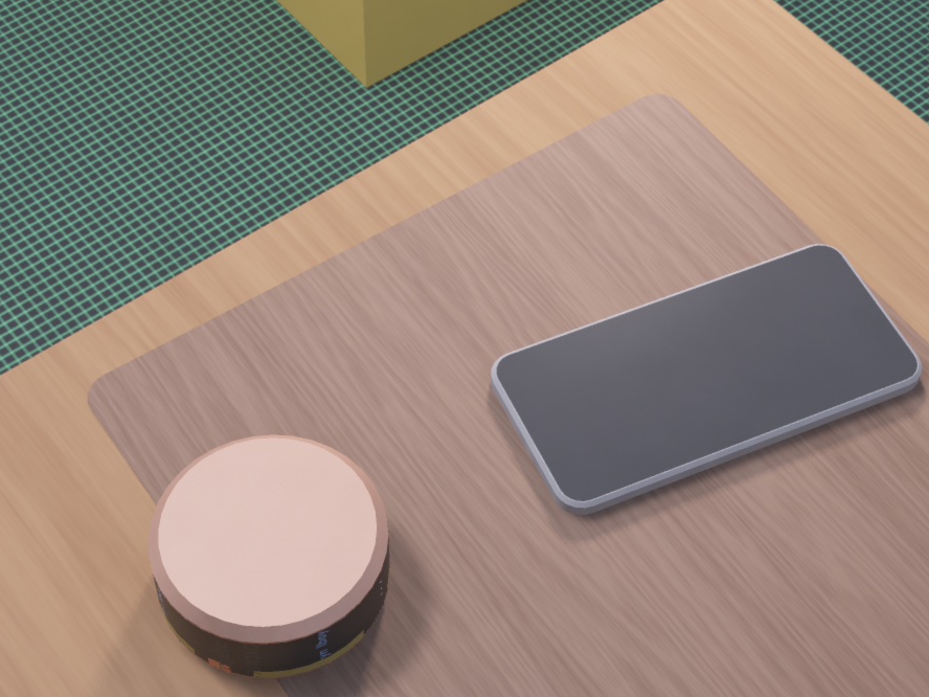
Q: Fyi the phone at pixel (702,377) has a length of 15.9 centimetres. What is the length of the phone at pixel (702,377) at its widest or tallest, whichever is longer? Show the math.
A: Physical span = 15.9 cm (as stated)
So the length is 15.9 cm.
